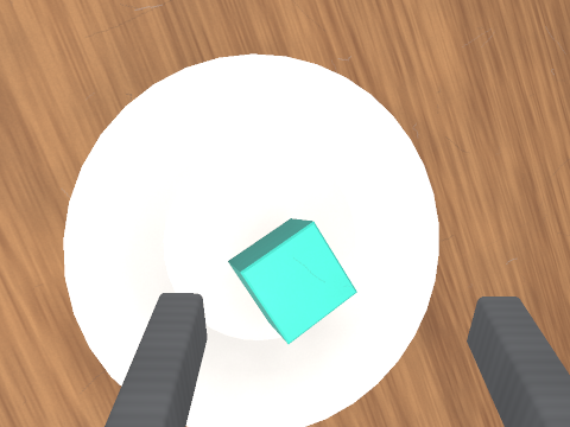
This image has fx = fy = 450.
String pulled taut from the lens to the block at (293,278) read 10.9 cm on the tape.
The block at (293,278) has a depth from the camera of 10.9 cm.
